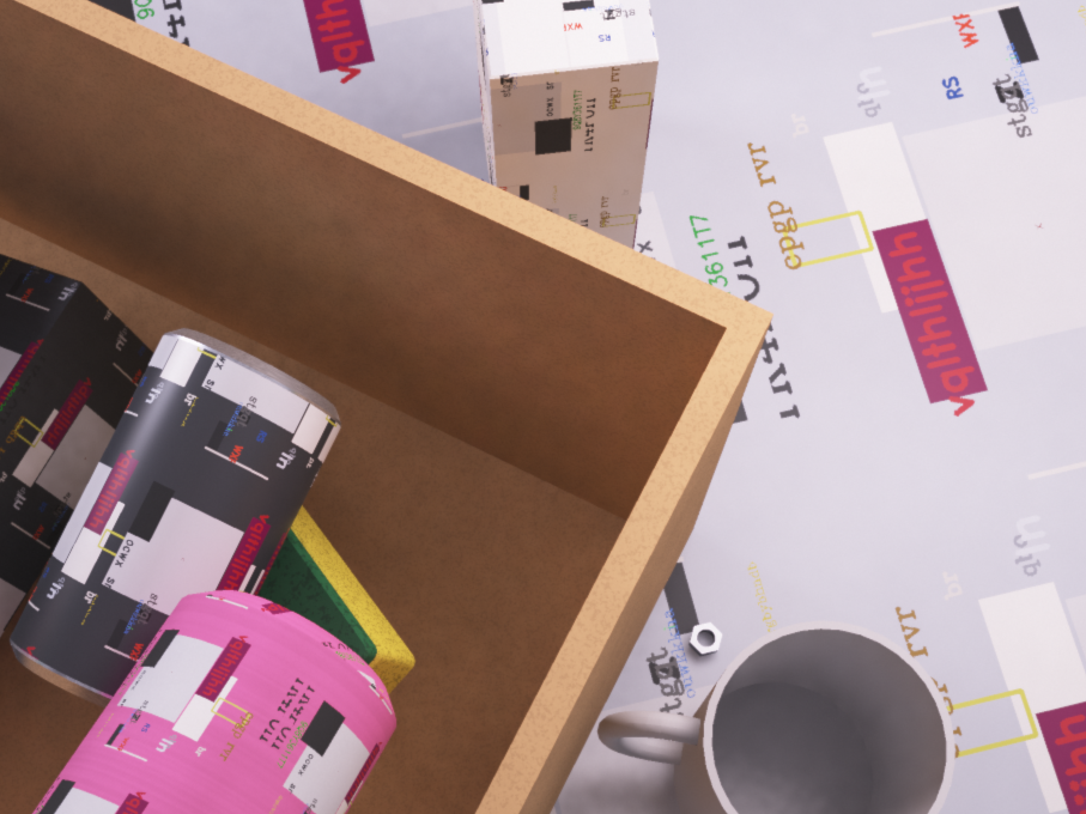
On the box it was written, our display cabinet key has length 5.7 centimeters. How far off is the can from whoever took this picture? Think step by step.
Real size: about 12.0 cm
Edges: (90, 700), (262, 362)
Size in pixels = sqrt((262 - 90)^2 + (700 - 362)^2) = 379 px
Focal length: about 1310 px
Distance = focal length * real size / size in pixels = 1310 * 12.0 / 379 = 41.5 cm
